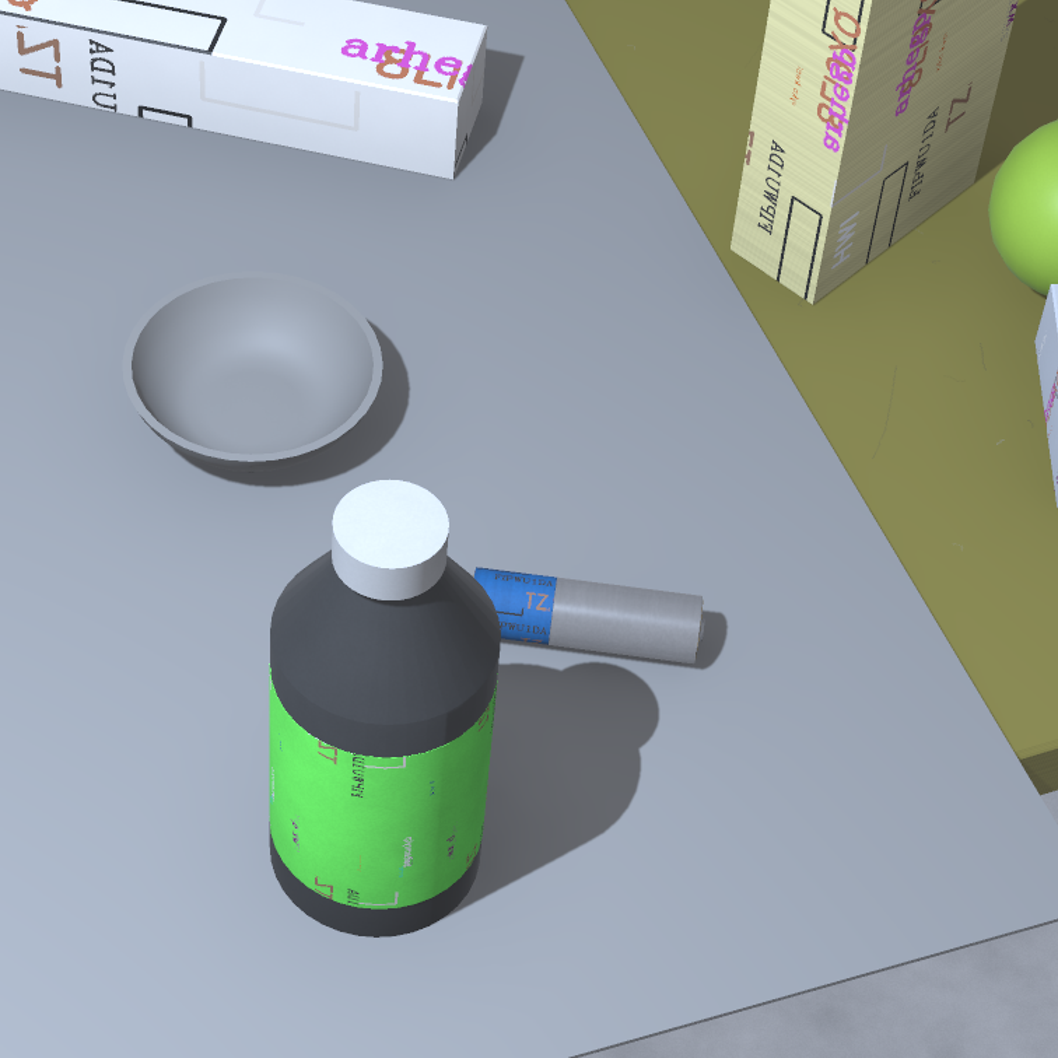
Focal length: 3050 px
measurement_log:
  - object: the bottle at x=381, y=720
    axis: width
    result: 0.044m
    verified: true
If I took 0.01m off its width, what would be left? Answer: 0.034m
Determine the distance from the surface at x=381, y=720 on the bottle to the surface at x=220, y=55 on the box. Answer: about 0.256m
